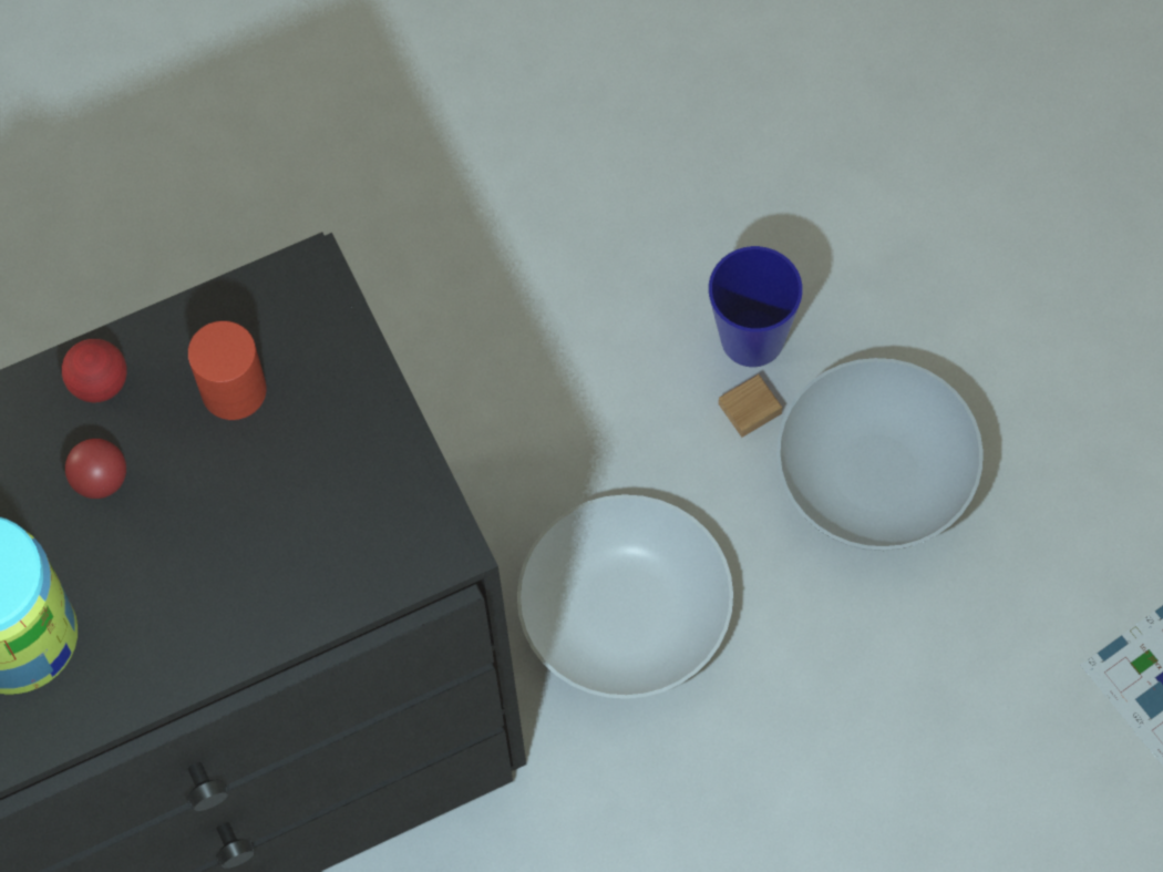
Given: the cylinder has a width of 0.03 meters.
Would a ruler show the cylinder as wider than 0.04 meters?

Nope.

